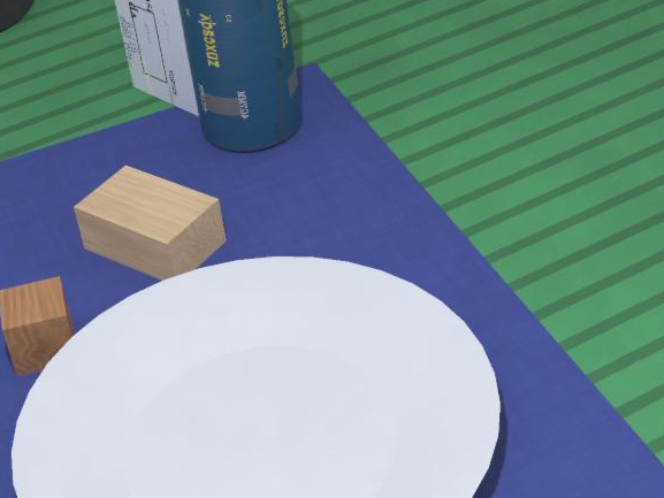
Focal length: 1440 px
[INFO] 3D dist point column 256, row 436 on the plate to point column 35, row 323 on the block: 0.136 m
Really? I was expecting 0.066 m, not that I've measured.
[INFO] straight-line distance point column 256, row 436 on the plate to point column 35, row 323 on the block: 0.136 m
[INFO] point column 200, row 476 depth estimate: 0.706 m
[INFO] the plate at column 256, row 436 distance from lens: 0.724 m
